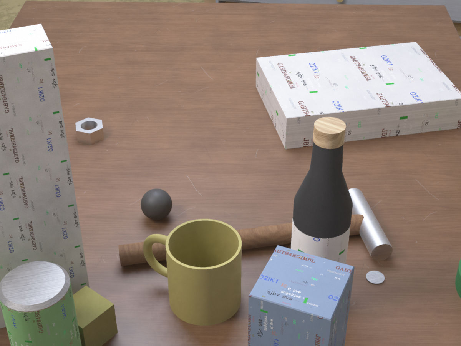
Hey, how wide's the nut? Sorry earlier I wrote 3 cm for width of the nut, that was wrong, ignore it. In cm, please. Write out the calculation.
Depth ~ 110.9 cm
Edge pixels: (76, 133), (102, 129)
Size in the image = sqrt((102 - 76)**2 + (133 - 129)**2) = 26 px
Focal length ~ 770 px
True size = depth * size in the image / focal length = 110.9 * 26 / 770 = 3.7 cm
